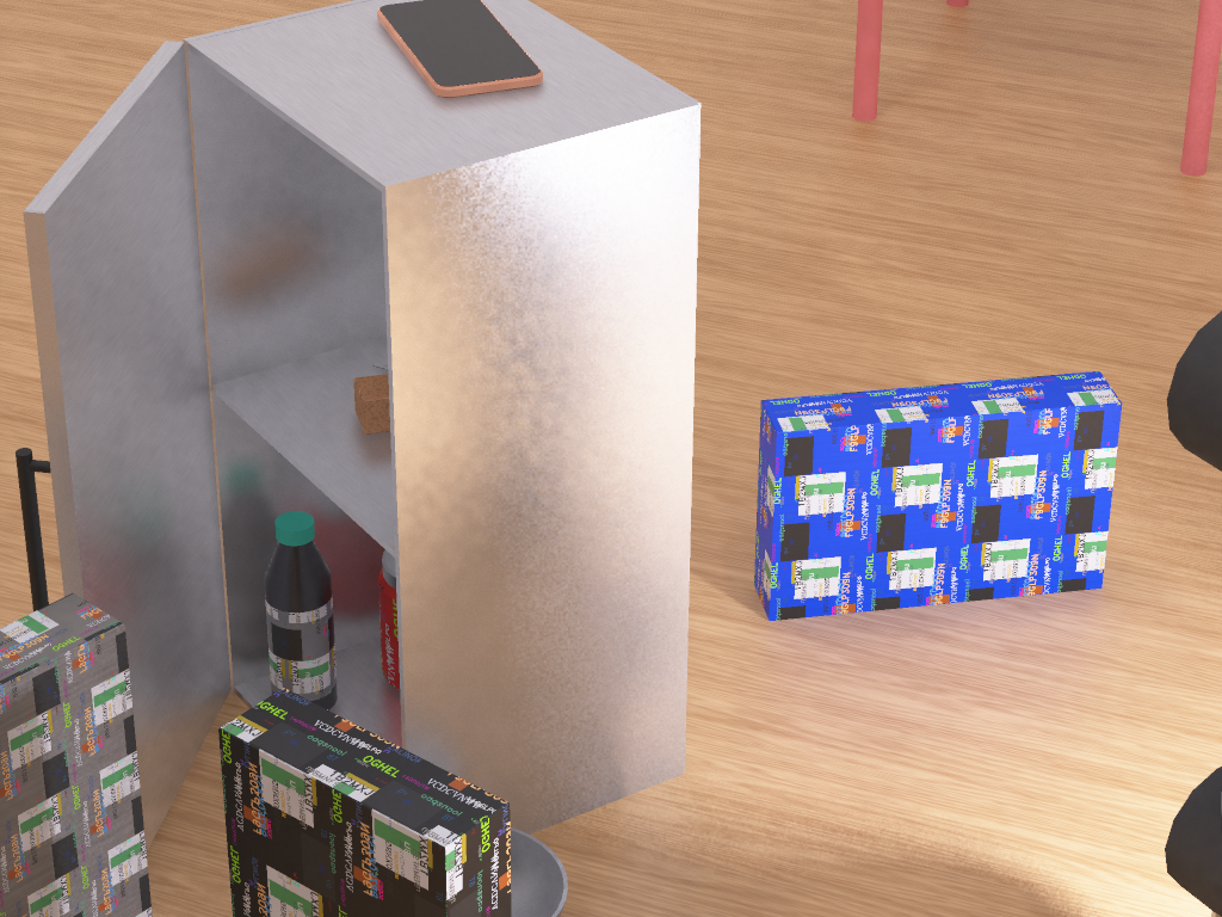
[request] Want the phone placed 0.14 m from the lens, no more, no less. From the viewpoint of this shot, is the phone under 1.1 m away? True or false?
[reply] False.
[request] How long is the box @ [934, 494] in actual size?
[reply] About 0.3 m.
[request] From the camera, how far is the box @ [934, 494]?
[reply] About 2.38 m.
